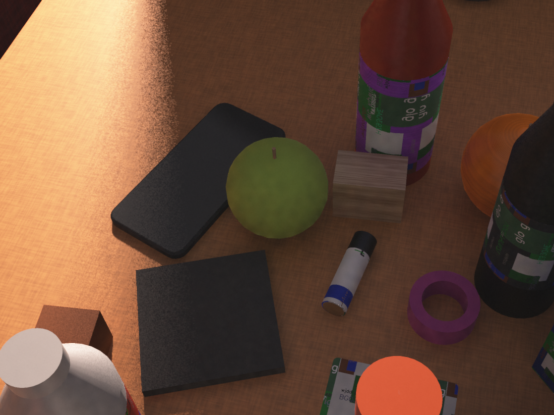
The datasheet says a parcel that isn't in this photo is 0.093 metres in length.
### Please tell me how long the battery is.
0.067 metres

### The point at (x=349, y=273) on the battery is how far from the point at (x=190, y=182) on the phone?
0.154 metres

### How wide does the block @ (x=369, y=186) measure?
0.053 metres

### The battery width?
0.018 metres

